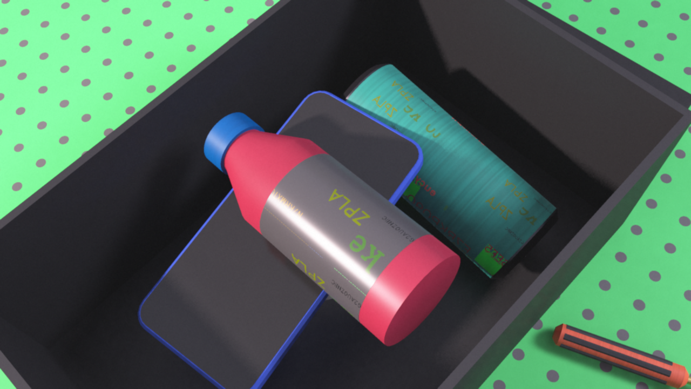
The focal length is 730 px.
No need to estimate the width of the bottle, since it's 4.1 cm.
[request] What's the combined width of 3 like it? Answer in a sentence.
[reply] It works out to 12.3 cm.
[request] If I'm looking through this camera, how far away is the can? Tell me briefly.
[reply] Depth: 32.4 cm.
